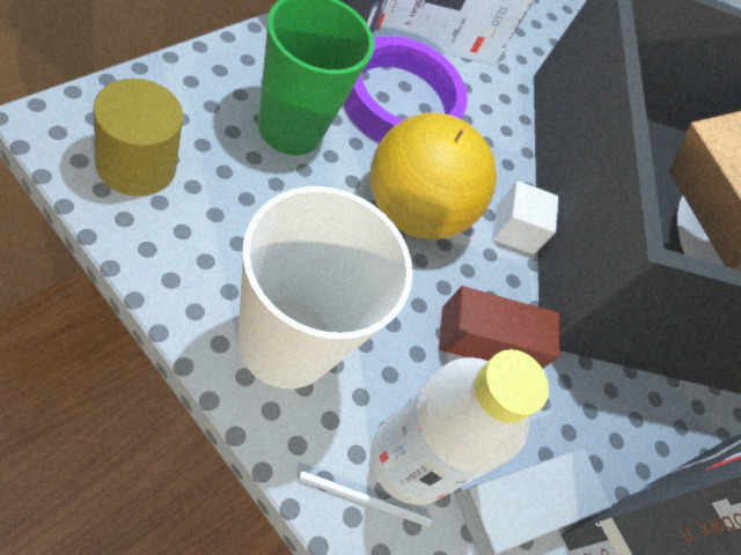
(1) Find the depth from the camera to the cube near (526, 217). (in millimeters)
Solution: 498 millimeters
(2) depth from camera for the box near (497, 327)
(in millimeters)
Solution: 446 millimeters
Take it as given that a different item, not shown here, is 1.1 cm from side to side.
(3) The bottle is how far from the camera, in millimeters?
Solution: 330 millimeters
